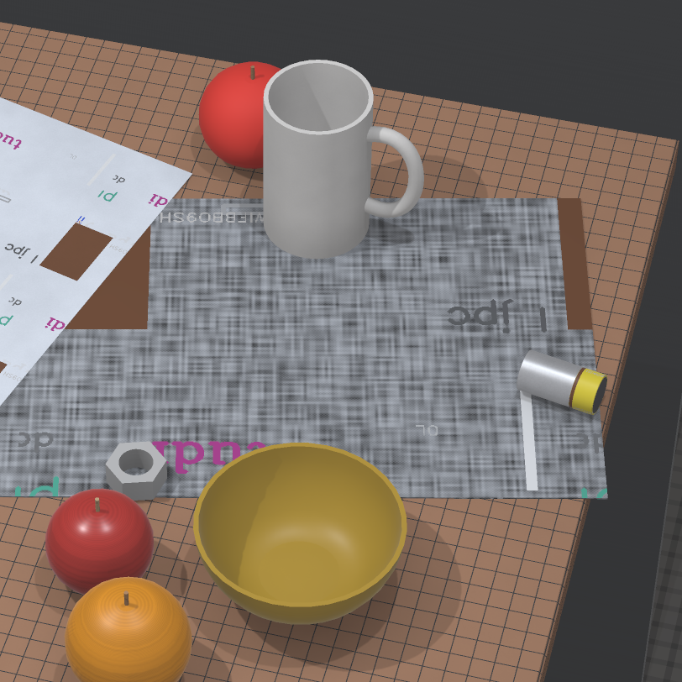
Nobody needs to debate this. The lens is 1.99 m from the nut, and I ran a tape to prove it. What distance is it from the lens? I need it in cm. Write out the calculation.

Distance = 199.0 cm (as stated)
There's nothing to calculate: the depth is 199.0 cm.
